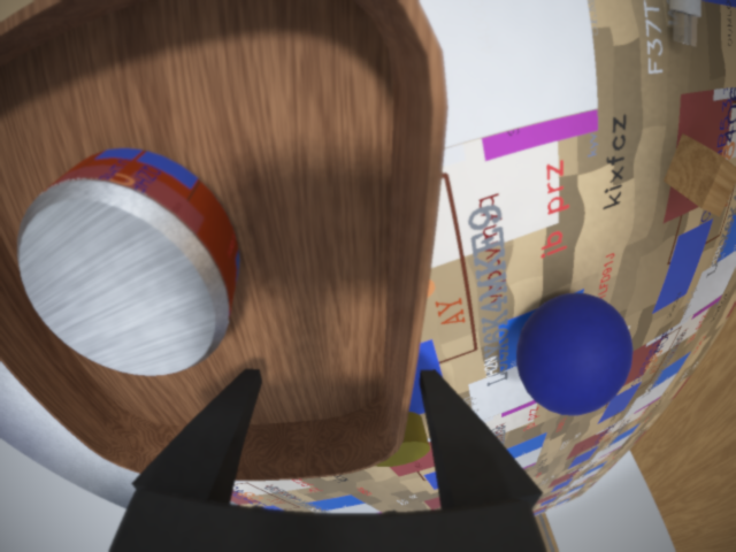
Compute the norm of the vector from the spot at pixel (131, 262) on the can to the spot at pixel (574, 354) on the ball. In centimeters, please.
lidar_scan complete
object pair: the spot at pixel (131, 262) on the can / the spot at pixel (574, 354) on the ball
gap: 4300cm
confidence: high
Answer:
About 17.5cm, going by the photo. Is 4300cm a typo?
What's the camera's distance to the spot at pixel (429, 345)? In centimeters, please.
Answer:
19cm or so.
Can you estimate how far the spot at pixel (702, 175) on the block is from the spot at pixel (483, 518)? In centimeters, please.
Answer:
Around 18.5cm, point to point.
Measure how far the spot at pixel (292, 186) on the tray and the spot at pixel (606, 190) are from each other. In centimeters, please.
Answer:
Straight line: 14.5cm.
